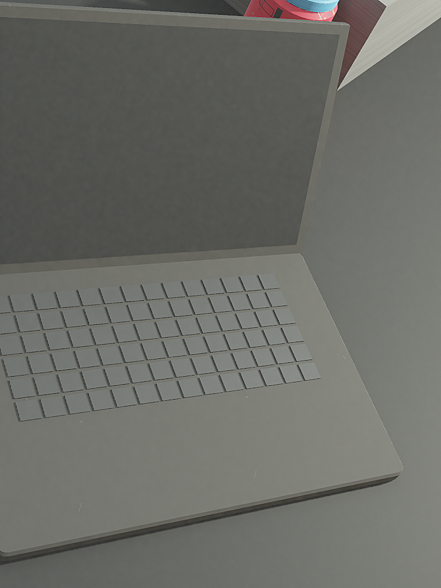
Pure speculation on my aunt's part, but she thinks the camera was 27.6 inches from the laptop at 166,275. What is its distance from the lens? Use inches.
34.5

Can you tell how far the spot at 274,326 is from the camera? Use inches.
34.9

